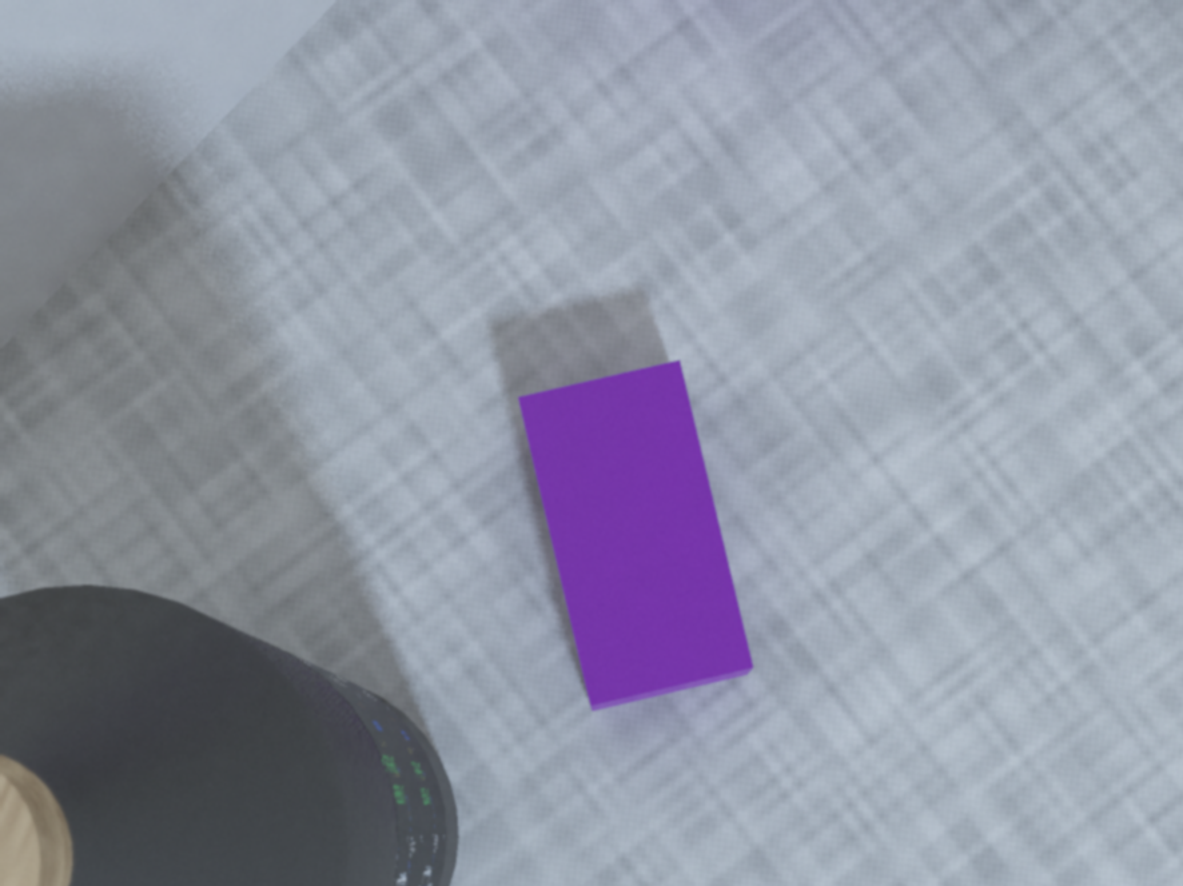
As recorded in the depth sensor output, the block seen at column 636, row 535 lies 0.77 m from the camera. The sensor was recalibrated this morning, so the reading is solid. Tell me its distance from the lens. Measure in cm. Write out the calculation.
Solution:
Distance from the camera ≈ 77.0 cm (given)
Answer: 77.0 cm
